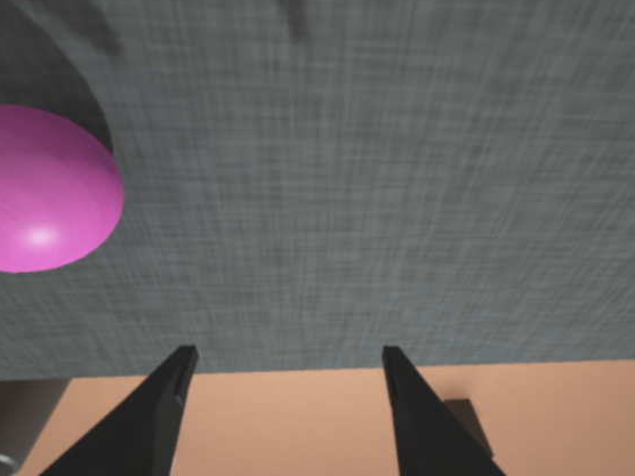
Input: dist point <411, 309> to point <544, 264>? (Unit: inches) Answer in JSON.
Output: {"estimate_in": 3.9}
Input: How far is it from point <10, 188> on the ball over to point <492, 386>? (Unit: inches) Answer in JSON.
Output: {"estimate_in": 79.8}
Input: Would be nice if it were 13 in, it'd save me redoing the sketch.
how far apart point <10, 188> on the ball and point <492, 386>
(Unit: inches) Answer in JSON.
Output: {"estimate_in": 79.8}
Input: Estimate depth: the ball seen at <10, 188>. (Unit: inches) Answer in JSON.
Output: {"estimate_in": 4}
